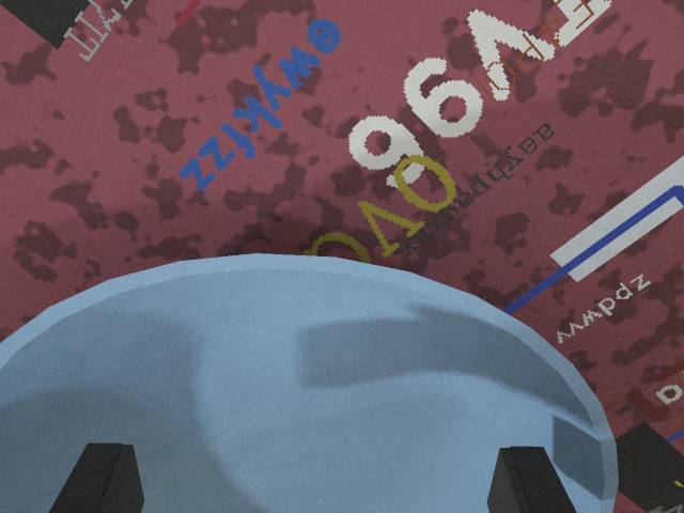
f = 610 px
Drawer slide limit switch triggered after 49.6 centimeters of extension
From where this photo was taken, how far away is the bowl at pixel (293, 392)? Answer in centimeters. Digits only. 15.2
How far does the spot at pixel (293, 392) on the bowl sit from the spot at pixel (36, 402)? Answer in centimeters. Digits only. 5.8
